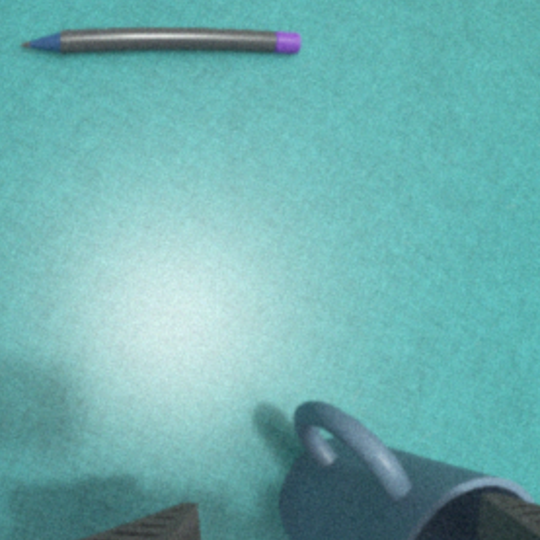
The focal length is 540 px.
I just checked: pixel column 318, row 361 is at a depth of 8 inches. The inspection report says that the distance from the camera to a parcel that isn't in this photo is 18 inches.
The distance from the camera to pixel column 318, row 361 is 8 inches.
